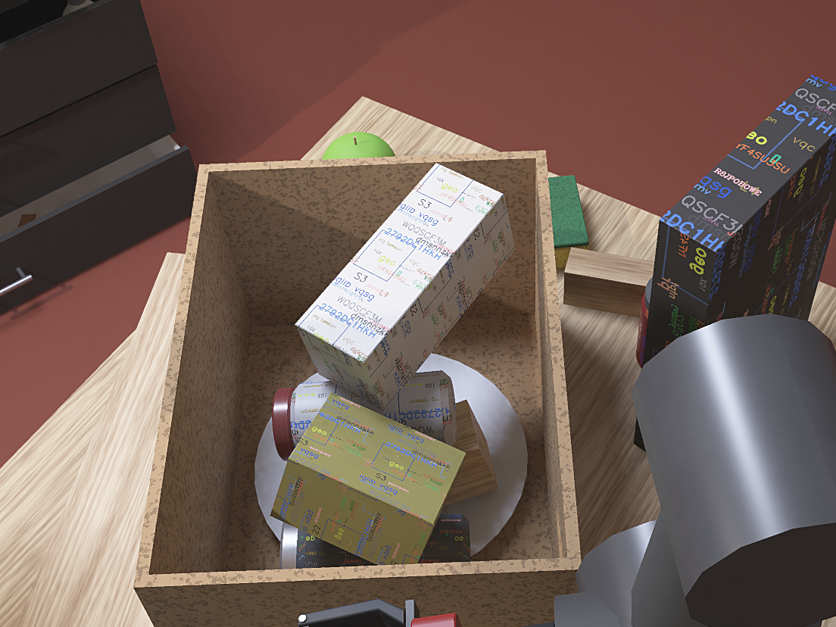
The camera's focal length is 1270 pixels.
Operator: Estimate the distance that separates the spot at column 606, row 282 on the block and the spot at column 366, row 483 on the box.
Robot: 40.5 cm
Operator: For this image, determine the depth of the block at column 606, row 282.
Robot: 123.7 cm
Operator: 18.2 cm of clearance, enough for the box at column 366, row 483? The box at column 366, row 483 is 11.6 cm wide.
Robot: yes
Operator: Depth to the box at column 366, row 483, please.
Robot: 92.4 cm
